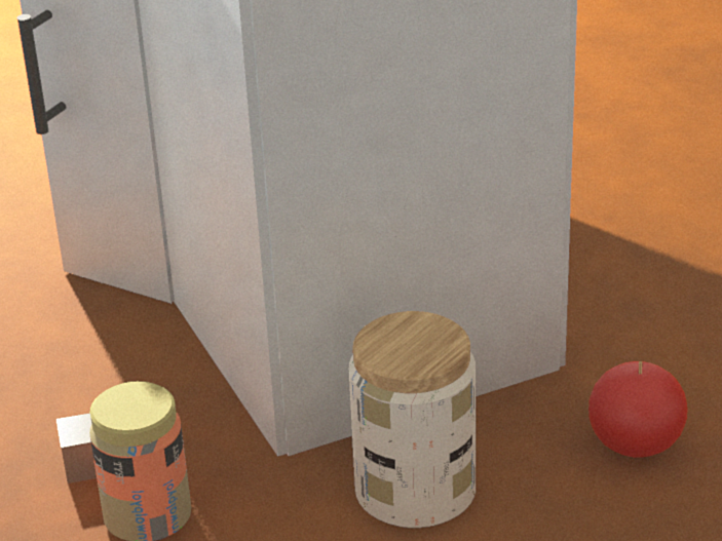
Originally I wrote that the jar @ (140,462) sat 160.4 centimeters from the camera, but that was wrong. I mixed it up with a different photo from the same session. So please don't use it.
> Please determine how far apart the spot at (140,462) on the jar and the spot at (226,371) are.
21.5 centimeters
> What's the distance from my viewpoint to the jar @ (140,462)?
119.1 centimeters
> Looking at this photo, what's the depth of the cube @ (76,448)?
128.3 centimeters
